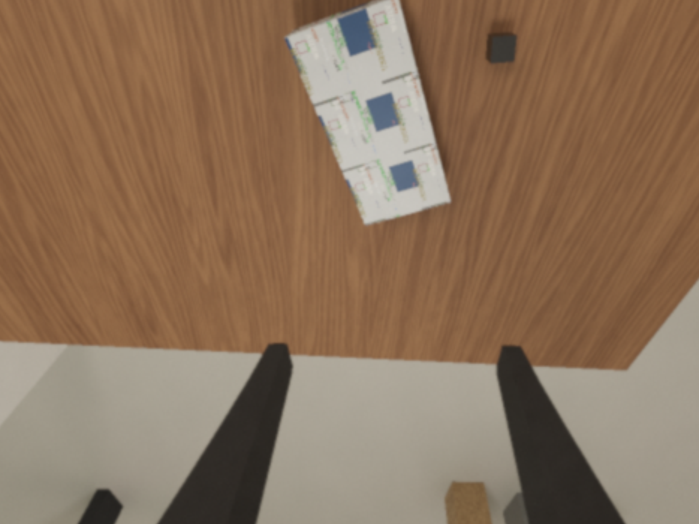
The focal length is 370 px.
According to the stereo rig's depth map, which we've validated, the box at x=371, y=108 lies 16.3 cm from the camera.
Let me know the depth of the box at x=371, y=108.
16.3 cm.

